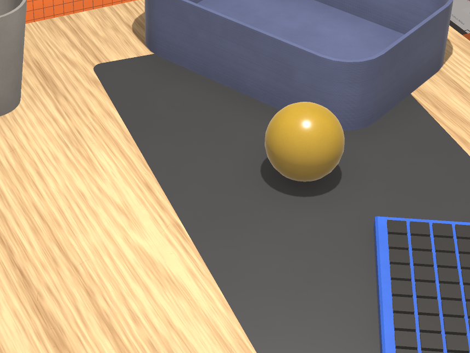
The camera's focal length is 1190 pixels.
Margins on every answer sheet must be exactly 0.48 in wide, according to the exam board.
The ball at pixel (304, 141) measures 2.7 in across.
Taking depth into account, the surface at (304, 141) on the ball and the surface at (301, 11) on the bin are 13.1 in apart.
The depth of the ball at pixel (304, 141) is 40.2 in.
